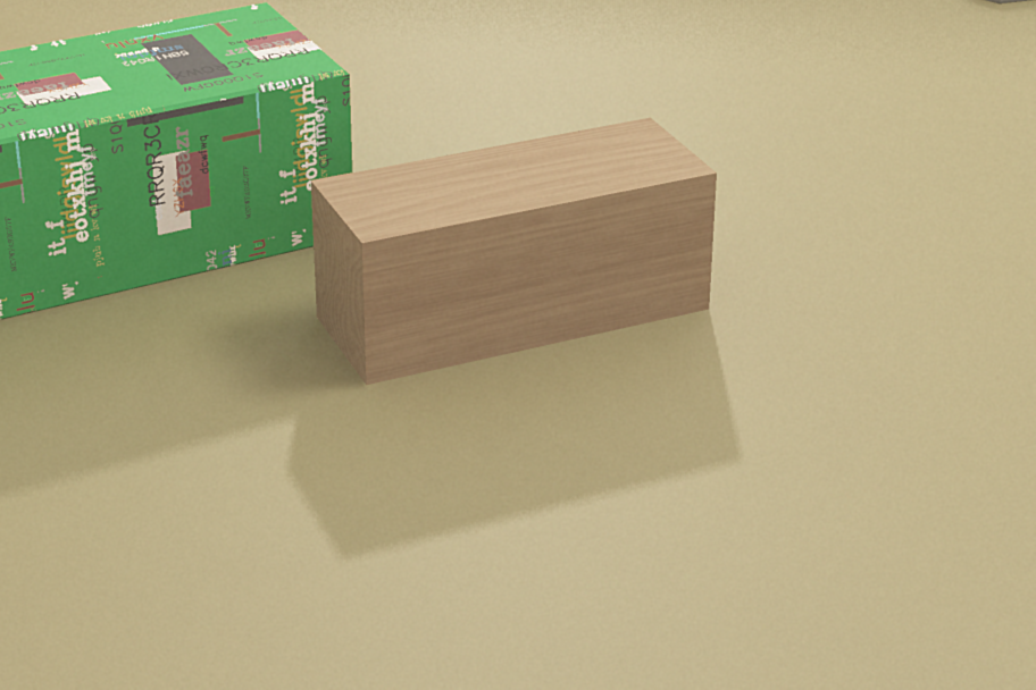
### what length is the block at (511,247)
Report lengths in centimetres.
8.5

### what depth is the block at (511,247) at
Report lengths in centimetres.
44.4

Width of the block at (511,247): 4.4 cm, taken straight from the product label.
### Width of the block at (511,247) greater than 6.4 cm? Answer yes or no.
No.

